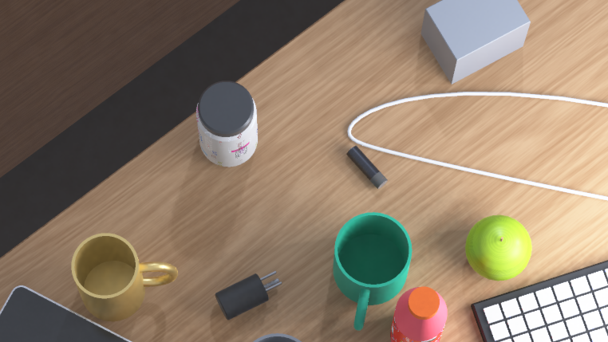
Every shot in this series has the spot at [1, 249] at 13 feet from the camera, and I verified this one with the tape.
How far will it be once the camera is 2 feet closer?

11 feet

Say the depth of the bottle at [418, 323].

approx. 8.6 feet

